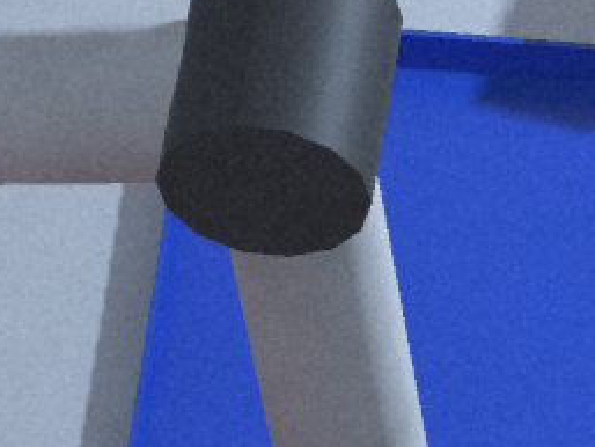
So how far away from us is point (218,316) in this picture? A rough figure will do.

Approximately 2.6 m.

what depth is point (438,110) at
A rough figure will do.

It's 2.6 m away.

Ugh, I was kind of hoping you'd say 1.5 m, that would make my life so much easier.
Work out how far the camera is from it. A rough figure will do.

About 2.6 m.

